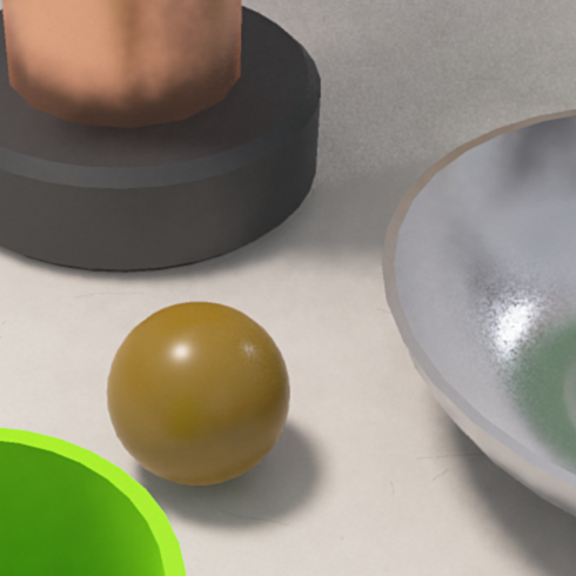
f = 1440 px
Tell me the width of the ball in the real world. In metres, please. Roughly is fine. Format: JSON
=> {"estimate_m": 0.04}
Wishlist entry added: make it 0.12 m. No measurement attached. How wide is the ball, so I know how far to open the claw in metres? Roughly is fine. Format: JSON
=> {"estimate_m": 0.04}
